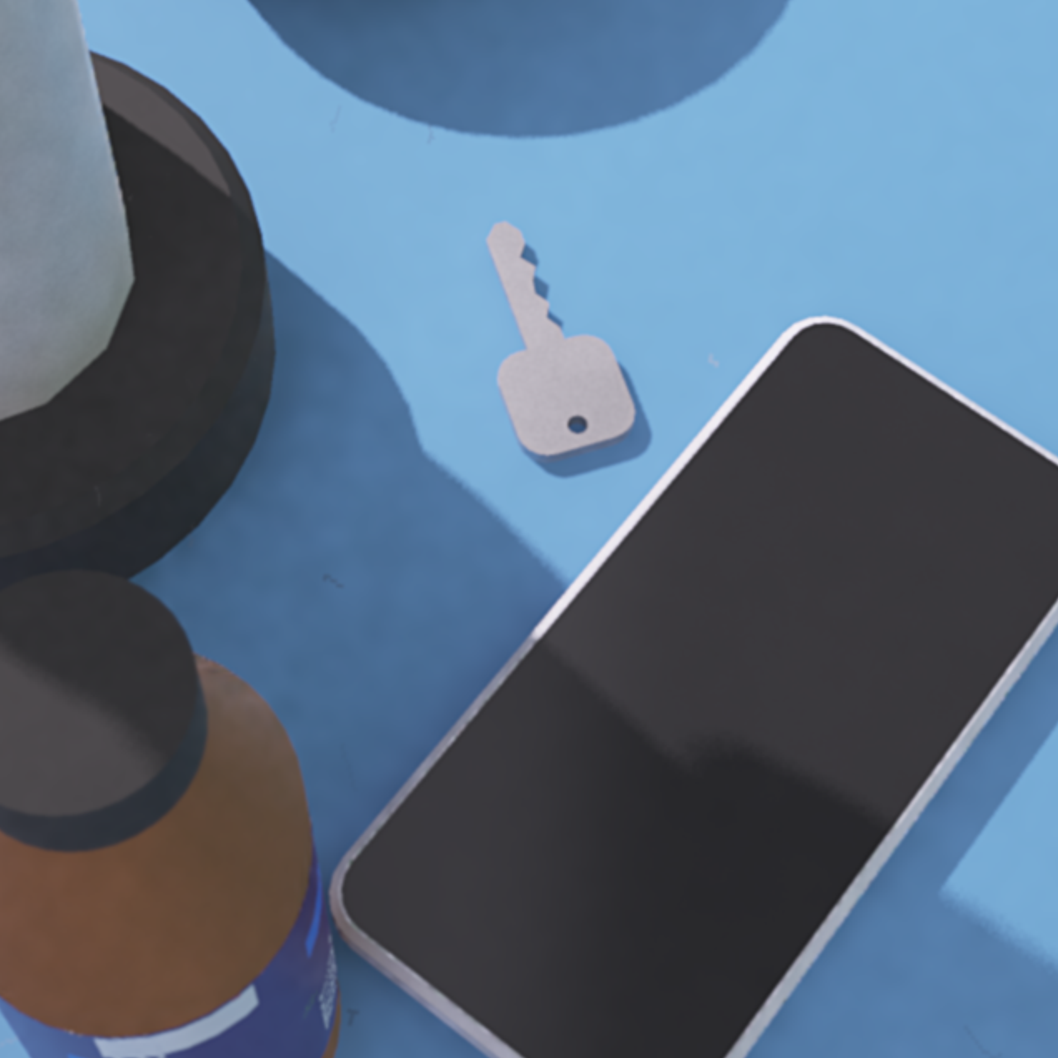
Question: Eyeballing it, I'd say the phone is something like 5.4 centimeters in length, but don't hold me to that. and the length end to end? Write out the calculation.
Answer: Distance ≈ 43.2 cm
Endpoints: (479, 1046), (953, 391)
Apparent size = sqrt((953 - 479)^2 + (1046 - 391)^2) = 809 px
Focal length ≈ 2450 px
Physical size = distance * apparent size / focal length = 43.2 * 809 / 2450 = 14.3 cm
